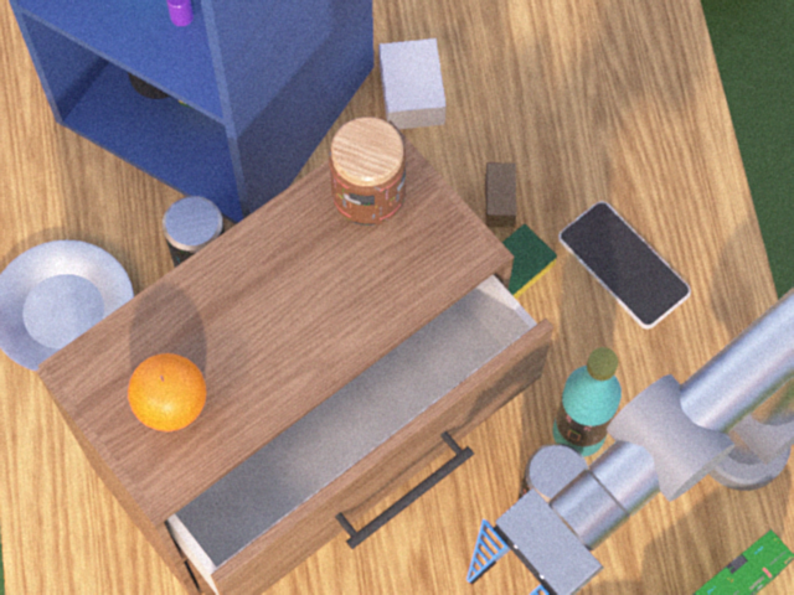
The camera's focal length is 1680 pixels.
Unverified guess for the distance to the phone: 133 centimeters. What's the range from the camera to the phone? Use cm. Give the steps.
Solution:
Actual span ≈ 15.5 cm
Endpoints: (577, 218), (670, 311)
Span in pixels = √((670 - 577)² + (311 - 218)²) = 132 px
Distance = focal length · actual span / span in pixels = 1680 · 15.5 / 132 = 197.3 cm
